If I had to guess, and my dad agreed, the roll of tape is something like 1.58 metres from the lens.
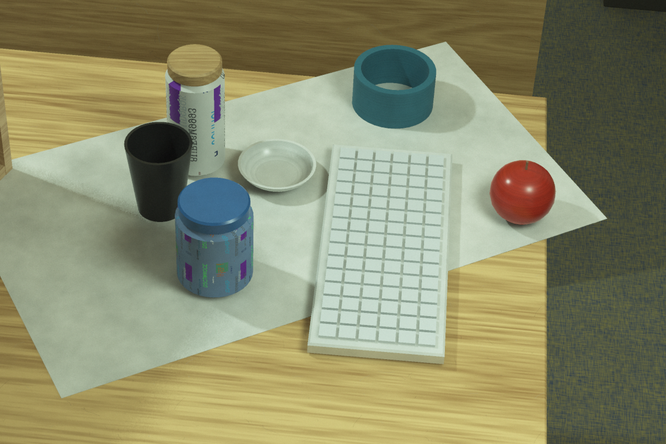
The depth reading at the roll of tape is 1.8 metres.
